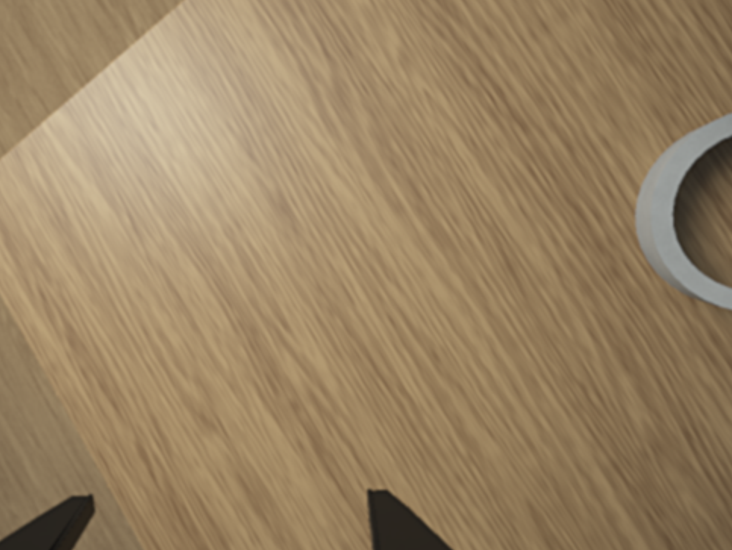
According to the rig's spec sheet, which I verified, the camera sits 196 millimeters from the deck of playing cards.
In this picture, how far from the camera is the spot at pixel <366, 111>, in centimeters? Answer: Approximately 31.3 cm.
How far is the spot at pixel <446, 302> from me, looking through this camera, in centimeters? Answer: Approximately 31.2 cm.
